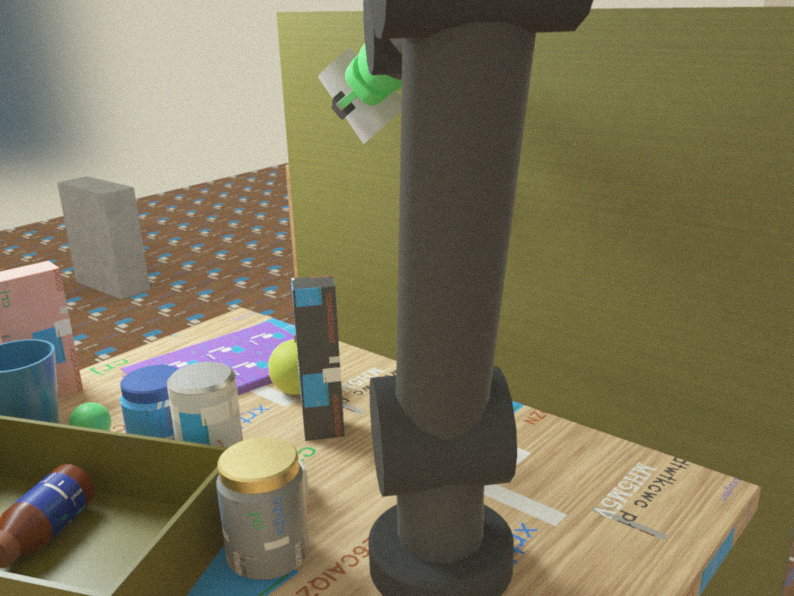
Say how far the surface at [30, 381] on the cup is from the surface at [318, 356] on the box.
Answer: 31 centimeters
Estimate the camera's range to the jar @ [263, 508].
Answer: 64.5 centimeters
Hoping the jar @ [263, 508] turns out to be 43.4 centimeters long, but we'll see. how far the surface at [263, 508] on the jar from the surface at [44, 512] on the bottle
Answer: 21.8 centimeters
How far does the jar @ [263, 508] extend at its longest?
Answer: 11.9 centimeters
